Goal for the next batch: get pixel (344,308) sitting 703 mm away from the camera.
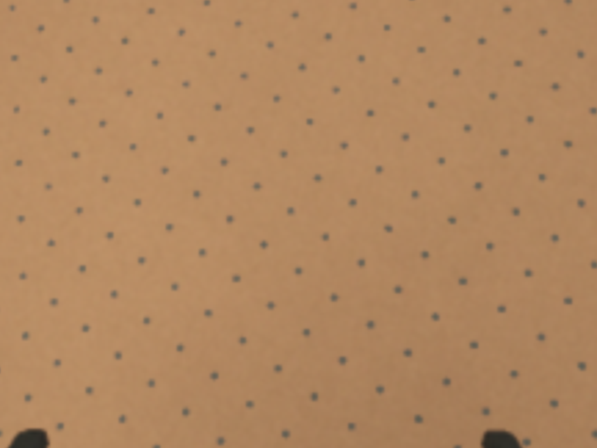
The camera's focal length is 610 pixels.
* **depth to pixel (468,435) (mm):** 152
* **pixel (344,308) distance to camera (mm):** 163
